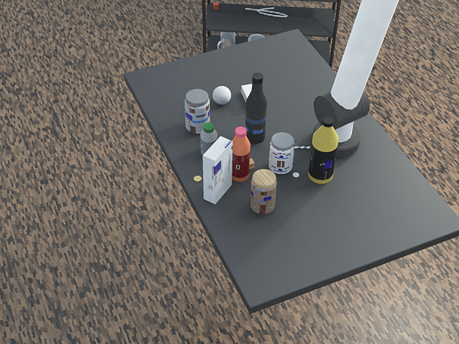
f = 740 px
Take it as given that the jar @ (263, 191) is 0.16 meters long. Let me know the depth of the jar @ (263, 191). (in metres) 2.49 meters
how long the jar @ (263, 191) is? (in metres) 0.16 meters
